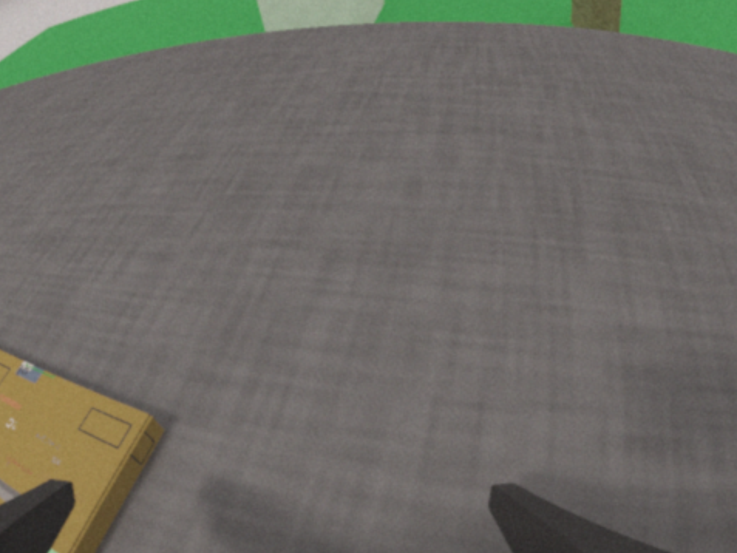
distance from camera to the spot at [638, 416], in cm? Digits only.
14.6
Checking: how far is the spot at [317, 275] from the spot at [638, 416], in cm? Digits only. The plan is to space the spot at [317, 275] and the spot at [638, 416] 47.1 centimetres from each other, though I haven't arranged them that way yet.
13.3
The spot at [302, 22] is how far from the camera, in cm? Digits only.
212
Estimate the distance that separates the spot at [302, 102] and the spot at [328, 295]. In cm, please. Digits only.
17.3
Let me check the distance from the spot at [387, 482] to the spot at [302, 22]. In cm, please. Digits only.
235.4
